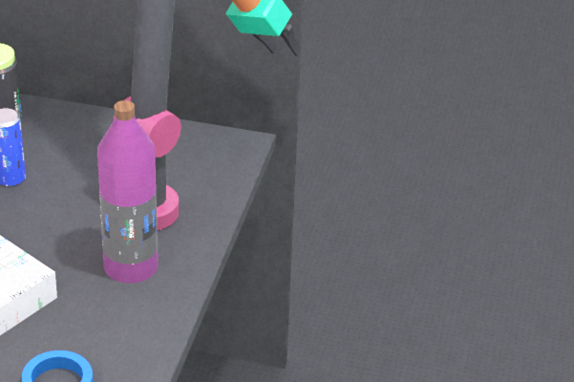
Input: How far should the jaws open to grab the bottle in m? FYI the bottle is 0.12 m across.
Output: 0.12 m
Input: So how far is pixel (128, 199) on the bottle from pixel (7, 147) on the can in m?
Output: approximately 0.48 m
